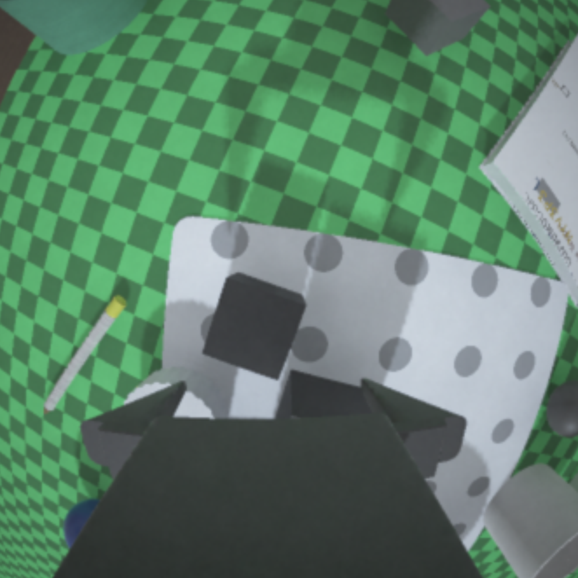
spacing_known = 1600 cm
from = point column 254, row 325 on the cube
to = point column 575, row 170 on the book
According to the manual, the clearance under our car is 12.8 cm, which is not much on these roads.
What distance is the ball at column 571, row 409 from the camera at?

15.7 cm

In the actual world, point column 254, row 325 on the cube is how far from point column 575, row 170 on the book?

1600 cm can't be right. It looks like about 23.4 cm.

